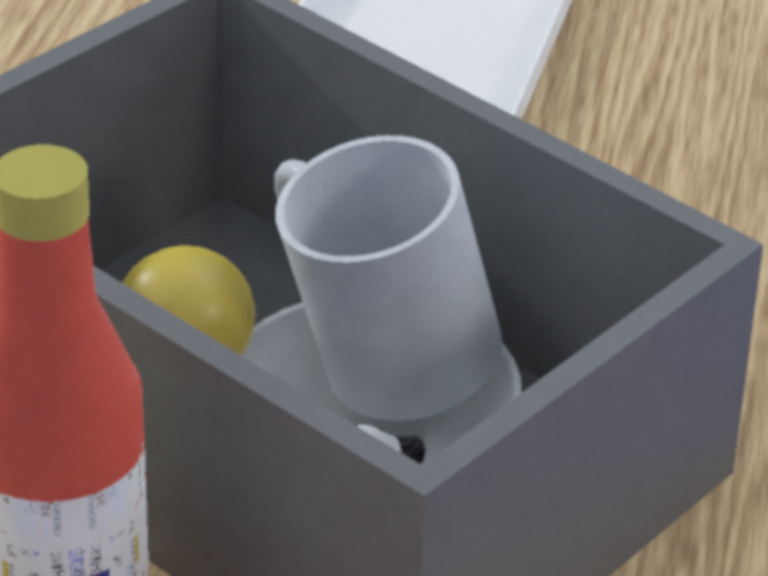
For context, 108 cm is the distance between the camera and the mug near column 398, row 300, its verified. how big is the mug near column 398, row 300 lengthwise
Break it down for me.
Distance ≈ 108.0 cm (as stated)
Opposite edges: (350, 143), (433, 414)
Size in the image = √((433 - 350)² + (414 - 143)²) = 283 px
Focal length ≈ 2650 px
Physical size = distance × size in the image / focal length = 108.0 × 283 / 2650 = 11.5 cm
